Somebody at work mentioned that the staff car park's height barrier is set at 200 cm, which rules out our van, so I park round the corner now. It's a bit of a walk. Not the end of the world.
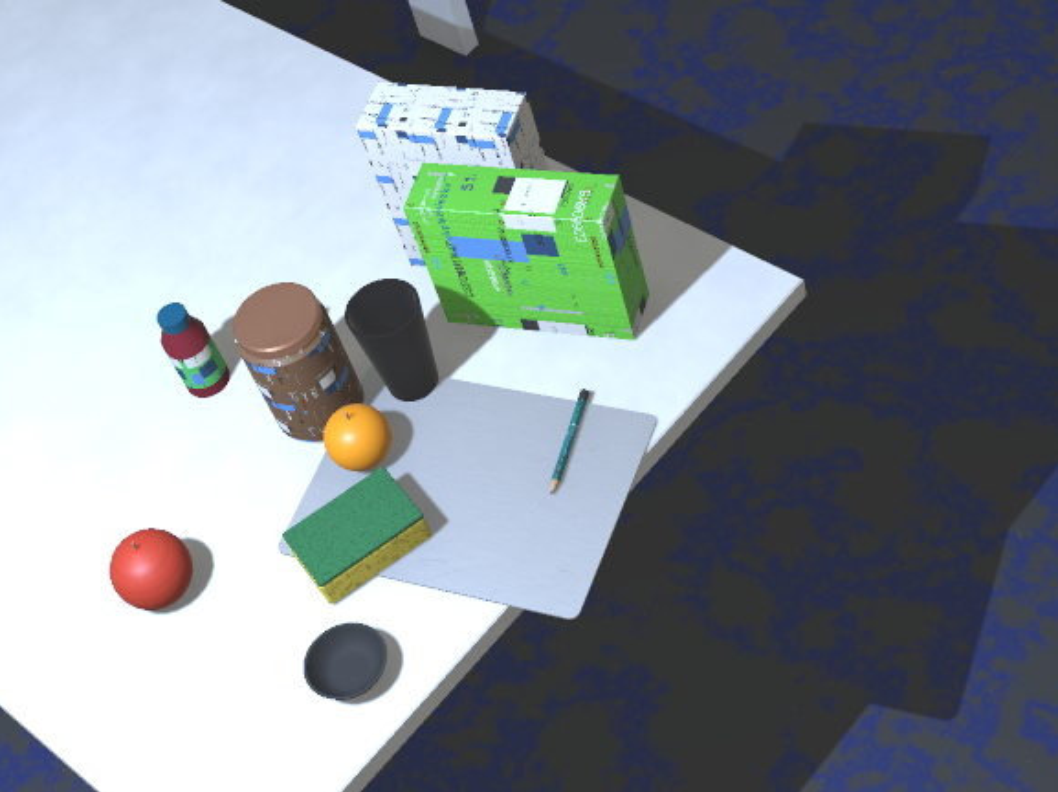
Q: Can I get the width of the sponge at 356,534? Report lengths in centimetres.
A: About 8 cm across.
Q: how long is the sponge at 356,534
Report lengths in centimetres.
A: That's around 11 cm.
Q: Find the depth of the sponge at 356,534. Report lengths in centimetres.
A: Estimated at 167 cm.
